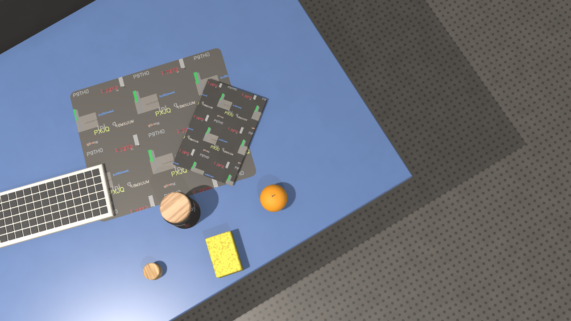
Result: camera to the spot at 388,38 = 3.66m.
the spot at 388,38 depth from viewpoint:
3.66m
